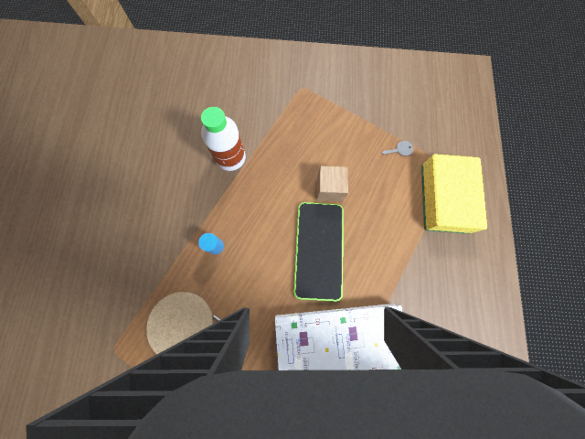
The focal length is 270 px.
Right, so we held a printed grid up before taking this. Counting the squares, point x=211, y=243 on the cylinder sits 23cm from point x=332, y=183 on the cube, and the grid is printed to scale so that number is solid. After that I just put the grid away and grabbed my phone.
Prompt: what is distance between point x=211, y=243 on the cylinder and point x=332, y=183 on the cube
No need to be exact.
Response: 23cm.

